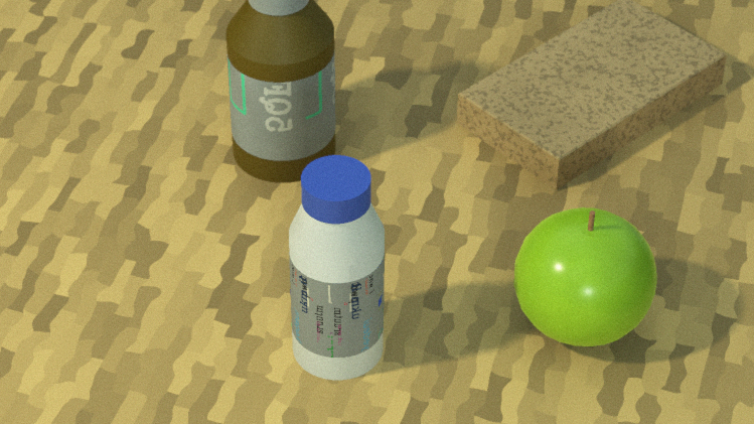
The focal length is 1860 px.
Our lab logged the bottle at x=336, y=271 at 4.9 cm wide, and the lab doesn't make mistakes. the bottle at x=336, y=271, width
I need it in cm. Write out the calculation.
True size ≈ 4.9 cm (as stated)
Answer: 4.9 cm
